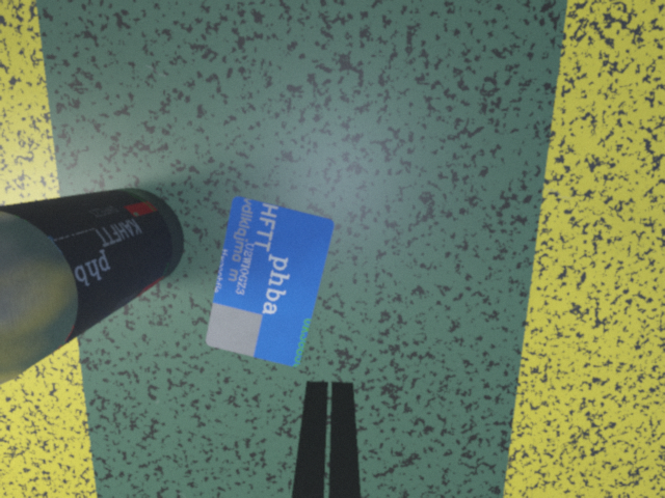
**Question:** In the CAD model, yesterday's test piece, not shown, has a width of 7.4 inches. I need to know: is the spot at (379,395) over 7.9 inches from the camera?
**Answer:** Yes.

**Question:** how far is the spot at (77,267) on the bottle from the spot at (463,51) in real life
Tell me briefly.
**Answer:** Estimated: 7.3 inches.

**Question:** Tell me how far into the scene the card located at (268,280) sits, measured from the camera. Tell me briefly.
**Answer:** Approximately 8.8 inches.

